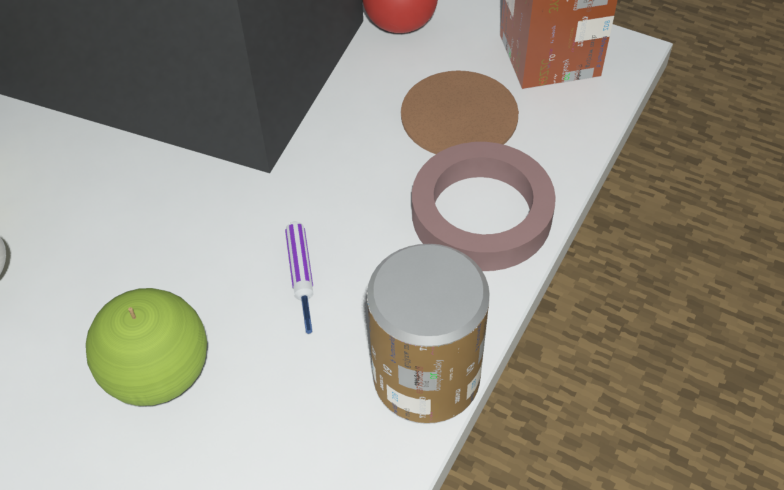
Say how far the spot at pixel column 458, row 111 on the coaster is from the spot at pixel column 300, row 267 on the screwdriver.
20.9 cm
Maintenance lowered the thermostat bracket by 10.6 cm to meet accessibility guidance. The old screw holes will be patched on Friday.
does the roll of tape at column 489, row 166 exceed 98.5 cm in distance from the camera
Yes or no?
no
